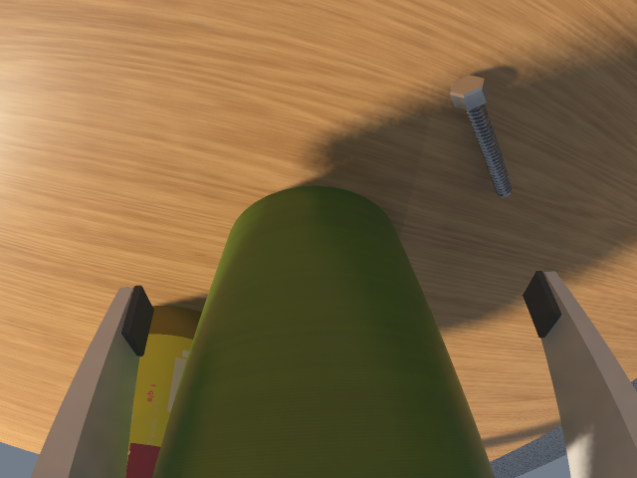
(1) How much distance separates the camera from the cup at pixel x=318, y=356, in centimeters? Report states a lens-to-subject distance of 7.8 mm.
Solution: About 7.8 cm, going by the photo. Is 7.8 mm a typo?
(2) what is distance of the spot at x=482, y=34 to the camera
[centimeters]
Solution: around 9.3 cm
